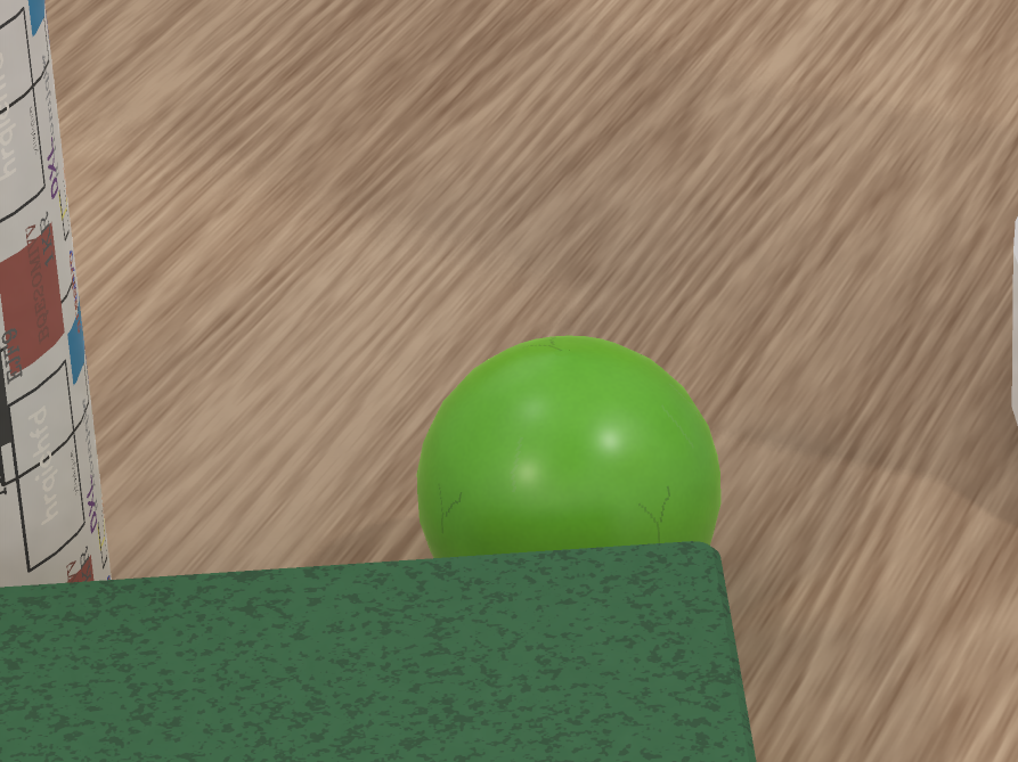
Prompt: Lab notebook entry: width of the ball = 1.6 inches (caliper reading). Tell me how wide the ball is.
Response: 1.6 inches.

